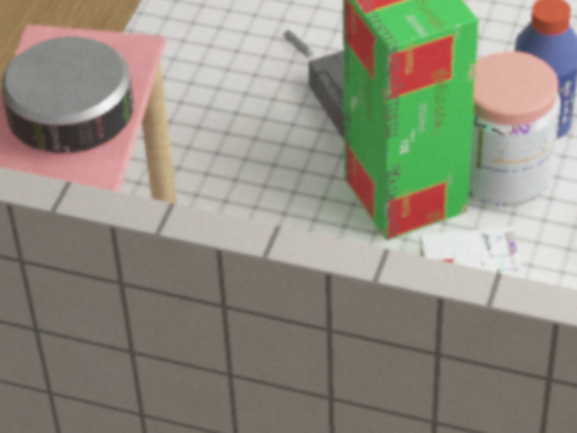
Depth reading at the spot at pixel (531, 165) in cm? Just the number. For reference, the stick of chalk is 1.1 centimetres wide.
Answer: 132.1
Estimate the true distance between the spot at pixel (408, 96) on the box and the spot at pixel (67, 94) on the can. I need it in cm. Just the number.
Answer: 24.4
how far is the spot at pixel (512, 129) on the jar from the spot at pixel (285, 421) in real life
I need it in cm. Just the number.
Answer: 53.9
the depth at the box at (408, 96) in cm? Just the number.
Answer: 123.6
